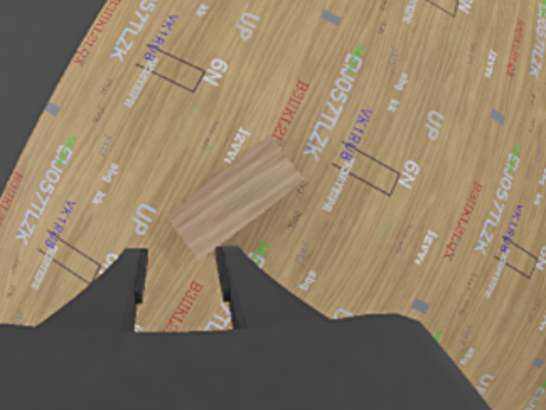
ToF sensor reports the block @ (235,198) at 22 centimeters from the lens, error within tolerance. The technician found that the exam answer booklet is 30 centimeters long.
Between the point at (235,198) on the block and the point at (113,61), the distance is 12 centimeters.
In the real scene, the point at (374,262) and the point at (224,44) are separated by 17 centimeters, point to point.
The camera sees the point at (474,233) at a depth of 26 centimeters.
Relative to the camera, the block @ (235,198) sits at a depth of 22 centimeters.
